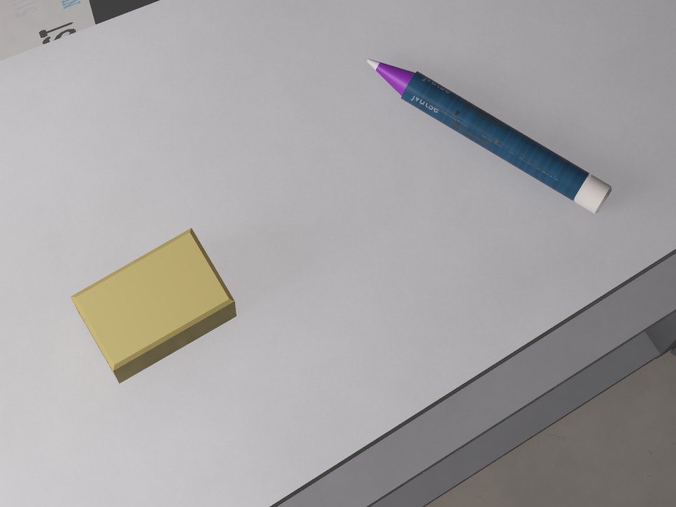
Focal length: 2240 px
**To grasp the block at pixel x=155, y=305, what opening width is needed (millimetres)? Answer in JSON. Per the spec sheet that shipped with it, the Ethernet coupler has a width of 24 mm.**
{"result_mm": 45}

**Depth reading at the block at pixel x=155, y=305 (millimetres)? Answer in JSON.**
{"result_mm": 713}

